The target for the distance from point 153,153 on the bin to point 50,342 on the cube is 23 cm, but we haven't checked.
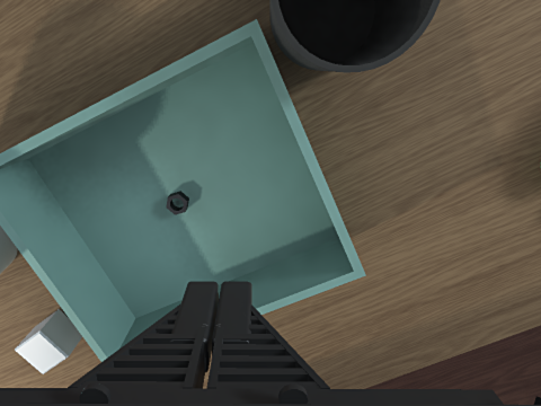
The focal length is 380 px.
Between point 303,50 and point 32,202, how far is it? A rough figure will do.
Approx. 24 cm
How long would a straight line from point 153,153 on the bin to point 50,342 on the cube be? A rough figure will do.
Approx. 19 cm
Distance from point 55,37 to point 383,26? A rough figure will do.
Approx. 23 cm
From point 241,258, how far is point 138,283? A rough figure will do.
Approx. 10 cm
